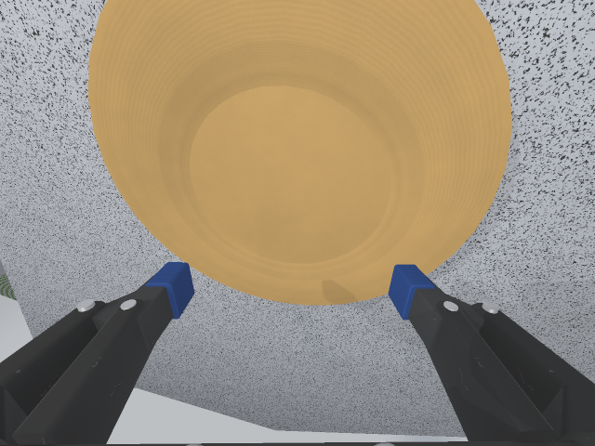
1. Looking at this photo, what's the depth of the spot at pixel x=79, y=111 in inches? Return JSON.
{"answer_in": 5.3}
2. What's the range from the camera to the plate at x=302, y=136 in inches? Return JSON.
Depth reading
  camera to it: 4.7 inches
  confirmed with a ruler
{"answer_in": 4.7}
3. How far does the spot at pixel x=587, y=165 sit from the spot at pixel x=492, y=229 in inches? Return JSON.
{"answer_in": 2}
